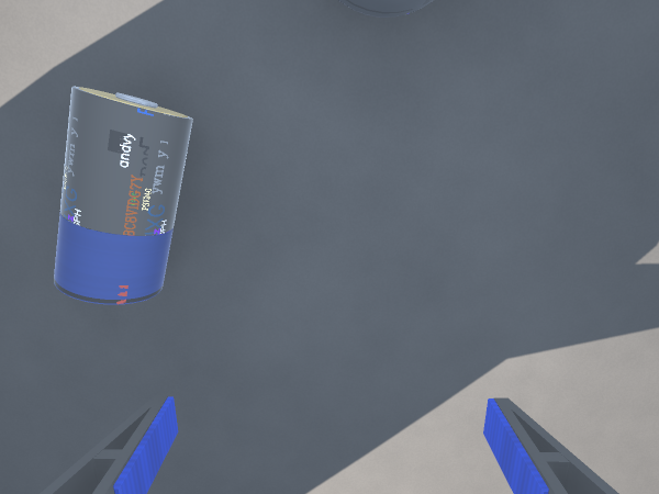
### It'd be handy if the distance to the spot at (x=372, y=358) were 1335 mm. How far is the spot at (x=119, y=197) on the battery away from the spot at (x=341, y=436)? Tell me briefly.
Close to 138 mm.

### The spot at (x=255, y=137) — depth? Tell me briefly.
Roughly 135 mm.

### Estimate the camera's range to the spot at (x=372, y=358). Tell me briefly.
Looks like 163 mm.

